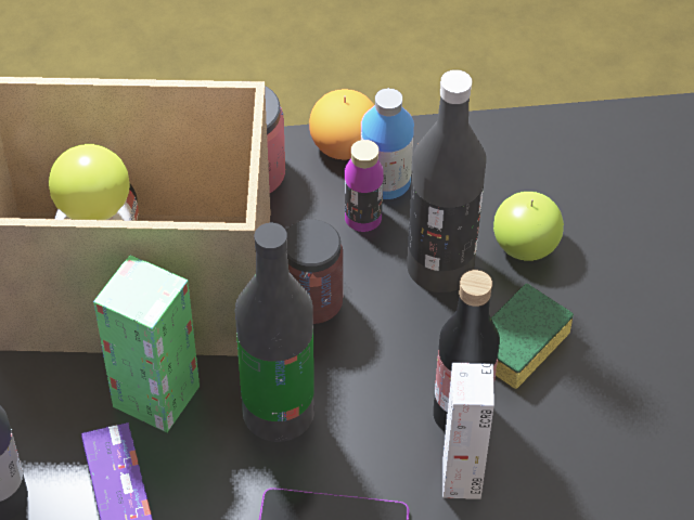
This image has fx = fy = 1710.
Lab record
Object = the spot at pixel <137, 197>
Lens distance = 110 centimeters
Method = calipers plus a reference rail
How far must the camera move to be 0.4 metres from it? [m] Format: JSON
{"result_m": 0.7}
